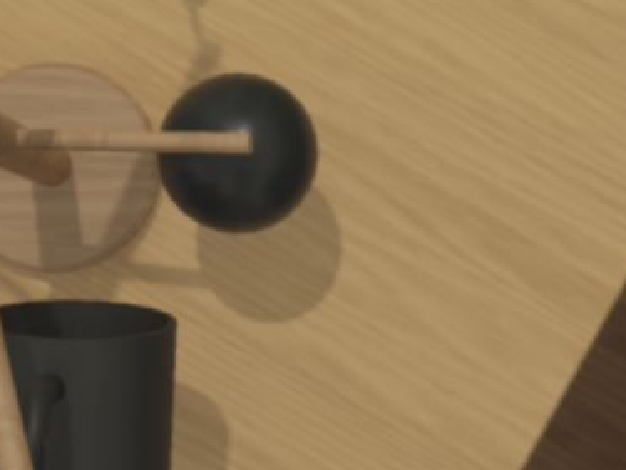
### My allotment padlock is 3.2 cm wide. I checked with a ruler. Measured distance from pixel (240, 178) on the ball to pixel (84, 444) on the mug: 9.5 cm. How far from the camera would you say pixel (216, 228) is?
42.3 cm

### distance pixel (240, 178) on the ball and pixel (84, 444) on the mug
9.5 cm

